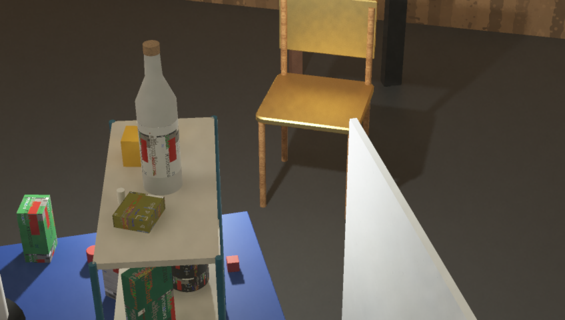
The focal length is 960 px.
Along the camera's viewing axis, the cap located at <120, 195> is 6 ft out.
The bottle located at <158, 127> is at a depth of 6 ft.
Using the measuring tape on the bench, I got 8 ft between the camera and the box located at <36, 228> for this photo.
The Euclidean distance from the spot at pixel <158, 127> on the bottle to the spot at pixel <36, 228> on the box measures 3 ft.
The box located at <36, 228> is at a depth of 8 ft.
